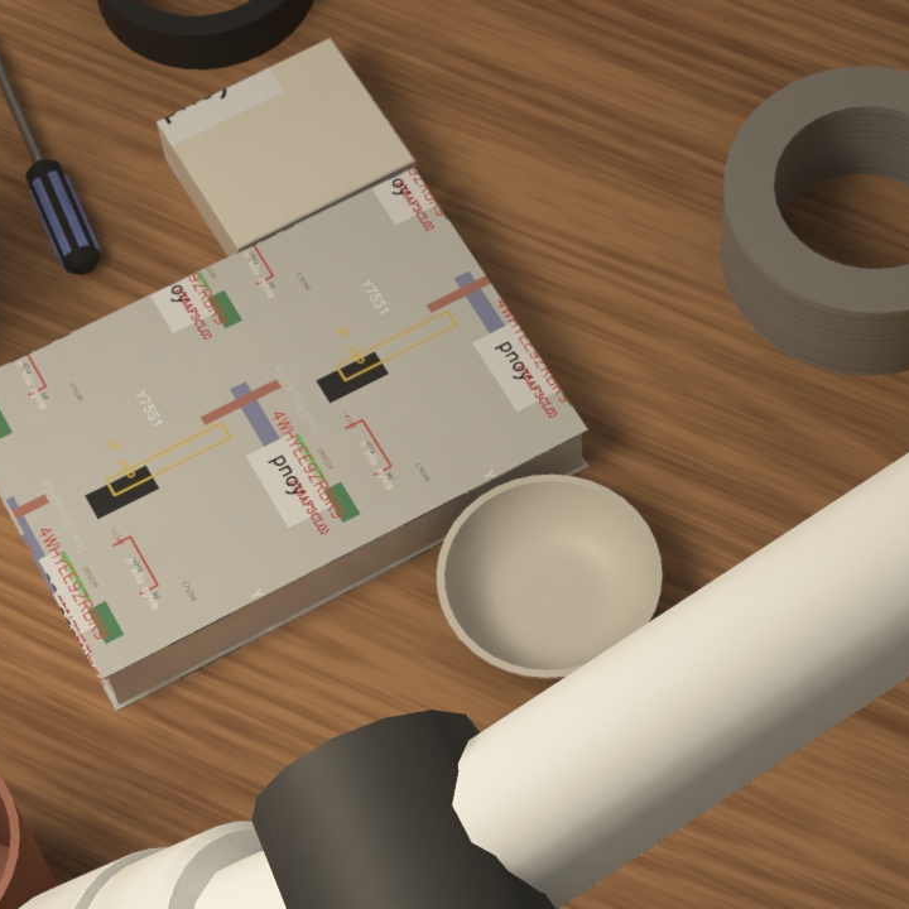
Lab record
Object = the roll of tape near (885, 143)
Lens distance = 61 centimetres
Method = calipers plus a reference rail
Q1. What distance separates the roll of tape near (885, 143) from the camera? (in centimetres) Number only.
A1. 61

